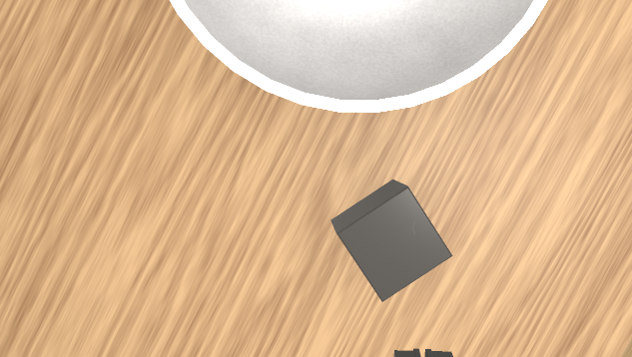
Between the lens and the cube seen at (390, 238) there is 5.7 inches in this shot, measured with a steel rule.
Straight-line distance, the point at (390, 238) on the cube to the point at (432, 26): 2.5 inches.
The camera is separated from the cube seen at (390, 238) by 5.7 inches.
